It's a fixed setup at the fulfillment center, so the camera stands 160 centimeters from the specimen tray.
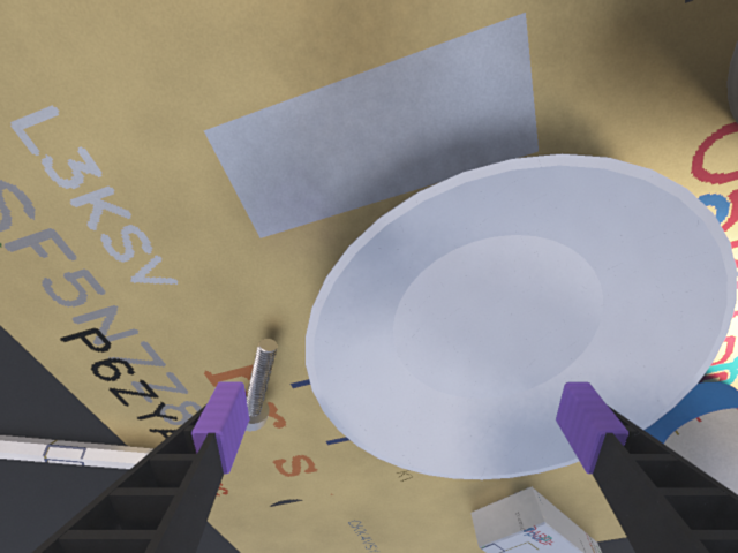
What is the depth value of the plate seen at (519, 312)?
15.6 centimeters
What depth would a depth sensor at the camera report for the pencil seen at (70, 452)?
19.5 centimeters
